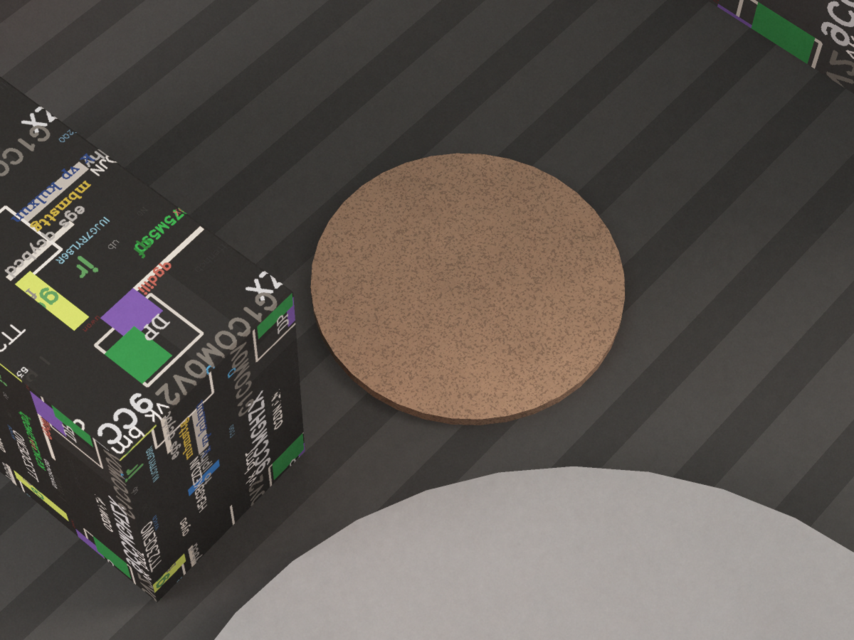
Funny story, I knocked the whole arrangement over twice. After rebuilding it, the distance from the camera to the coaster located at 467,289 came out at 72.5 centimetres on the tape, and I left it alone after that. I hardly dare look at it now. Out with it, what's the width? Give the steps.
Depth = 72.5 cm (from the question)
Opposite edges: (311, 289), (624, 289)
Apparent size = 624 - 311 = 313 px
Focal length ≈ 1870 px
Physical size = depth × apparent size / focal length = 72.5 × 313 / 1870 = 12.1 cm
